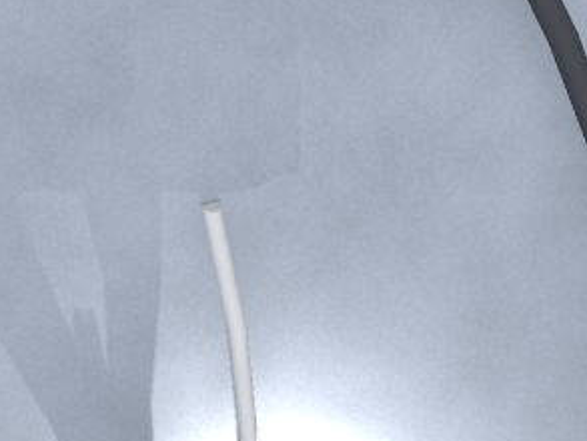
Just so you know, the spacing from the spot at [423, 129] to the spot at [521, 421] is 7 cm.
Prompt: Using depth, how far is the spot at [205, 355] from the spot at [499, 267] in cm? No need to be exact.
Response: about 7 cm

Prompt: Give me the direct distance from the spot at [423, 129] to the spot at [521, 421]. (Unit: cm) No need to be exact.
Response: 7 cm

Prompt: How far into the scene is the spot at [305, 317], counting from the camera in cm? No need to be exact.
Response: about 18 cm

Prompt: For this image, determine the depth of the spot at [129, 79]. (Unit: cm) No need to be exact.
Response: about 16 cm

